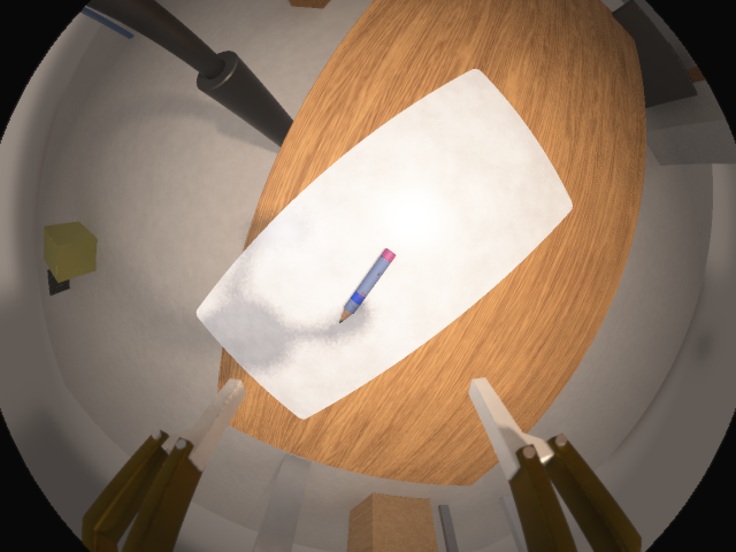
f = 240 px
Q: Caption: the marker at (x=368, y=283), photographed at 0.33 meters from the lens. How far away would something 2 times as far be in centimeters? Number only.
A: 66
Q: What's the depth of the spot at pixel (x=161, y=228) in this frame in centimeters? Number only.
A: 96.1
